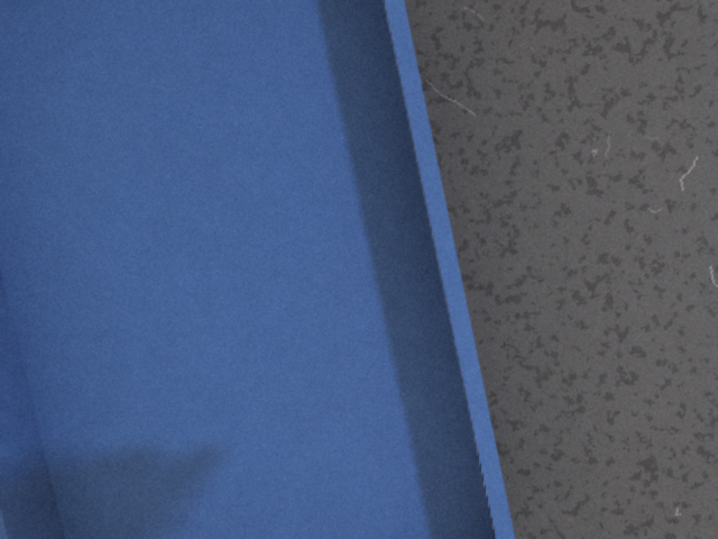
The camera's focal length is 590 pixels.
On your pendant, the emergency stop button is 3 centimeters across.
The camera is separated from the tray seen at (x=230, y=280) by 24.7 centimeters.
